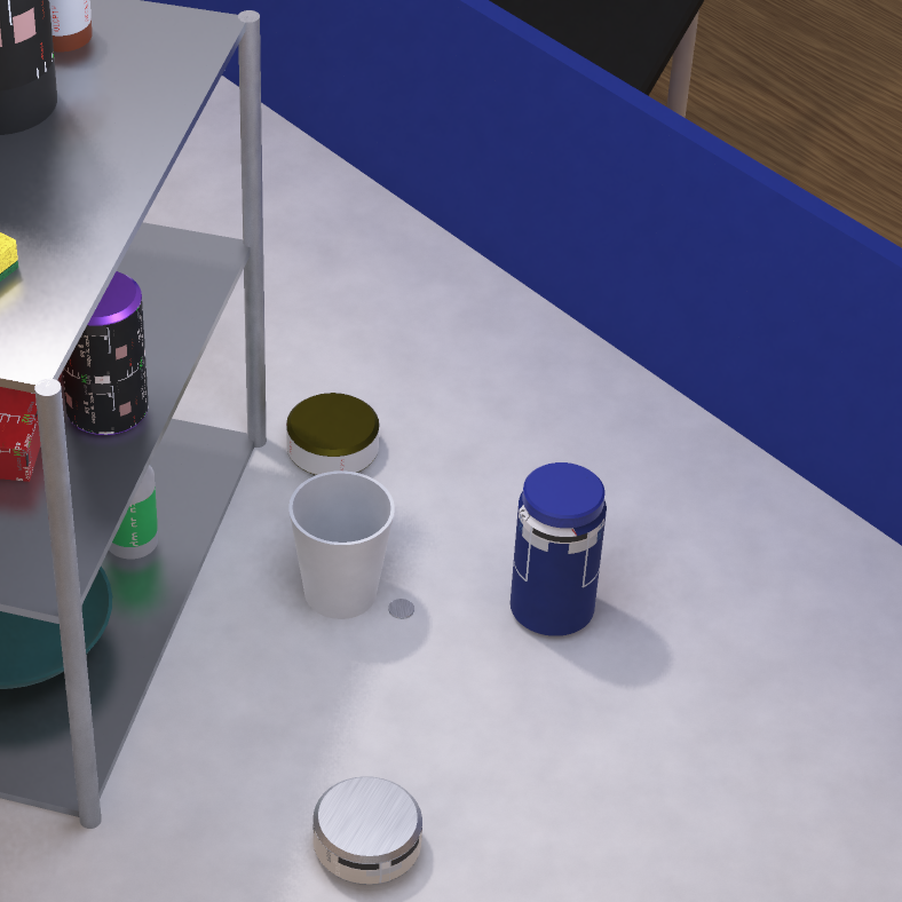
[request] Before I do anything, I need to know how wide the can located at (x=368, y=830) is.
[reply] Approximately 8 centimeters.
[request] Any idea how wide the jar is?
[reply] 7 centimeters wide.
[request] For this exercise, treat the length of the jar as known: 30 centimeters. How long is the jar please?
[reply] It's 30 centimeters long.
